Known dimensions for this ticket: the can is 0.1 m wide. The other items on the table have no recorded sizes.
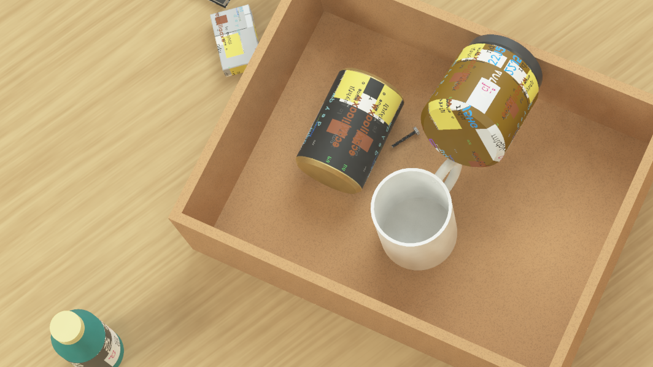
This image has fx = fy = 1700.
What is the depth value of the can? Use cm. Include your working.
True size ~ 10.0 cm, as given
Edges: (318, 114), (382, 146)
Apparent size = sqrt((382 - 318)**2 + (146 - 114)**2) = 72 px
Distance = focal length * true size / apparent size = 1700 * 10.0 / 72 = 236.1 cm
